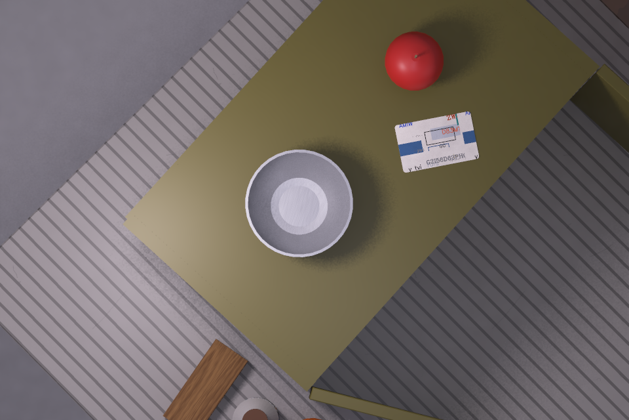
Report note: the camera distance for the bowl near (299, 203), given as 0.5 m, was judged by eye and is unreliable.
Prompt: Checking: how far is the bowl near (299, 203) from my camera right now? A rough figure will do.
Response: 2.5 m

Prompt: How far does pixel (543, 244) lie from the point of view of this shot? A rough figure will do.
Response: 2.7 m

